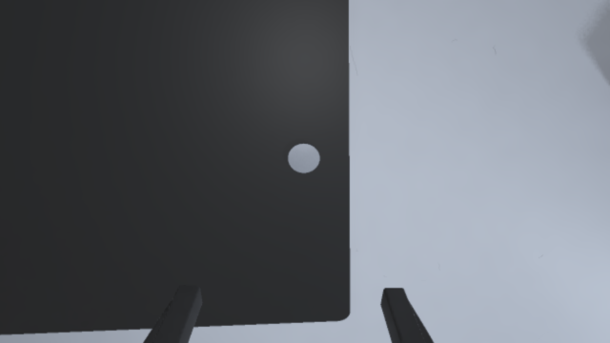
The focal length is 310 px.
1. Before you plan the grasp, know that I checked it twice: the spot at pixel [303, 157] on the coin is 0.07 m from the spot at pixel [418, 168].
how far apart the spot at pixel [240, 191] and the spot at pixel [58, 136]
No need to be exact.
0.11 m
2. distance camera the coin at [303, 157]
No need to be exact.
0.18 m
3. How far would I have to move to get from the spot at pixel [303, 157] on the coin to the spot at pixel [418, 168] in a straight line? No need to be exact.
0.07 m
